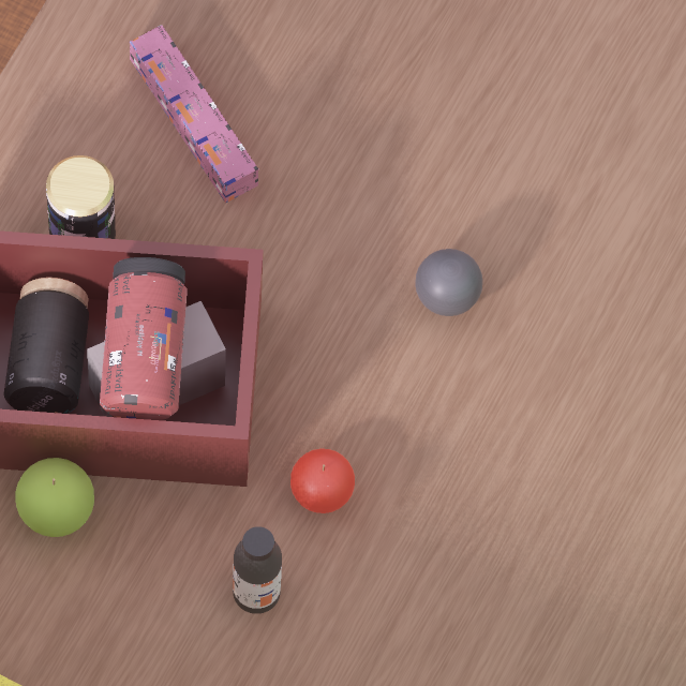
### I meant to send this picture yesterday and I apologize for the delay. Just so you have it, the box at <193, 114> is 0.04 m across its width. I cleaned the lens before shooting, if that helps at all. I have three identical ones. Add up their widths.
0.12 m

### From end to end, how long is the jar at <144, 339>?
0.14 m

